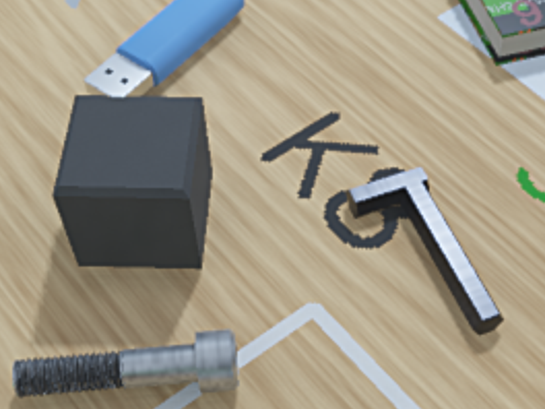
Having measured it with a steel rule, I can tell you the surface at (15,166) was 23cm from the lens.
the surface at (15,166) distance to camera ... 23cm
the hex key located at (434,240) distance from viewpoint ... 20cm
